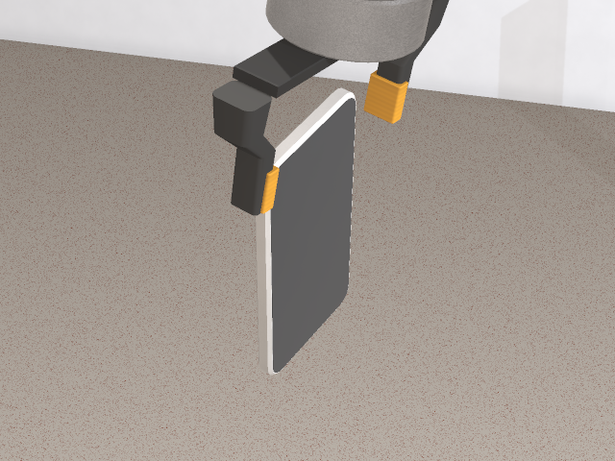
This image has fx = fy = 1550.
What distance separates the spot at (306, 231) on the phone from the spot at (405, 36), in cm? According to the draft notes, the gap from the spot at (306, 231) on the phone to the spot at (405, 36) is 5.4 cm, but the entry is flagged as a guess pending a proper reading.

That's roughly 11.5 cm.

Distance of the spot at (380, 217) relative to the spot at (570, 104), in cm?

I'd say 83.5 cm.

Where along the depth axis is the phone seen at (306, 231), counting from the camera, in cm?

I'd say 70.1 cm.

